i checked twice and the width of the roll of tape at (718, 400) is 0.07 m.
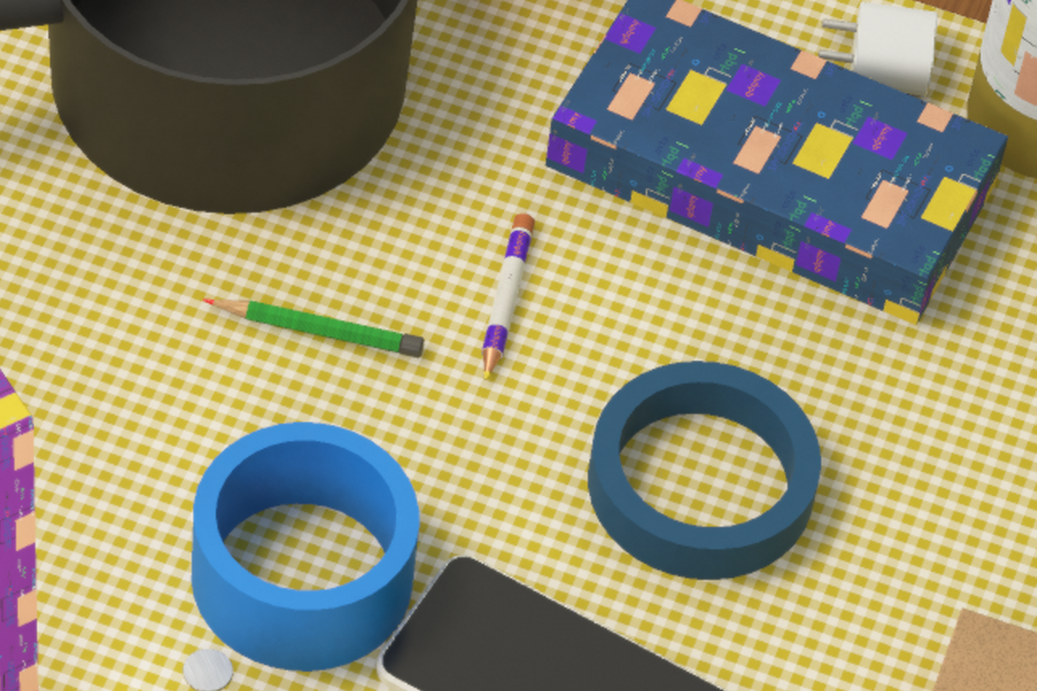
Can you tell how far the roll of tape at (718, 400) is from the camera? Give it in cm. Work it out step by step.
True size ~ 7.0 cm (your figure)
Edge pixels: (591, 448), (815, 492)
Apparent size = sqrt((815 - 591)**2 + (492 - 448)**2) = 228 px
Focal length ~ 4490 px
Distance from the camera = focal length * true size / apparent size = 4490 * 7.0 / 228 = 137.9 cm
